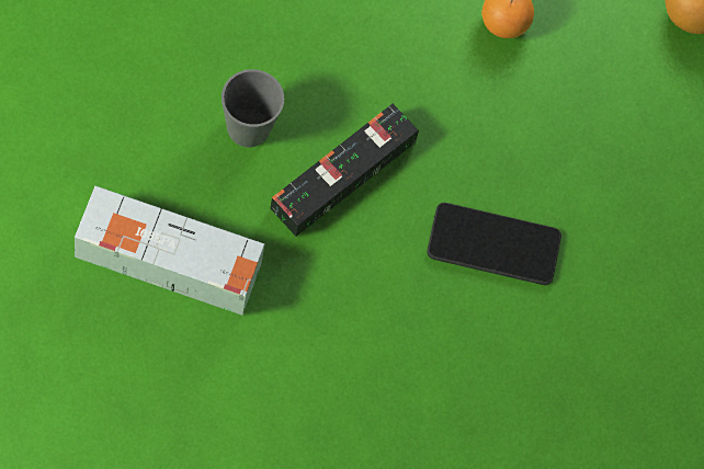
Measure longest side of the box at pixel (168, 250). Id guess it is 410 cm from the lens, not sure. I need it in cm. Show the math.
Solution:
Distance ~ 348.9 cm
Edges: (81, 220), (254, 280)
Size in the image = sqrt((254 - 81)**2 + (280 - 220)**2) = 183 px
Focal length ~ 3000 px
True size = distance * size in the image / focal length = 348.9 * 183 / 3000 = 21.3 cm
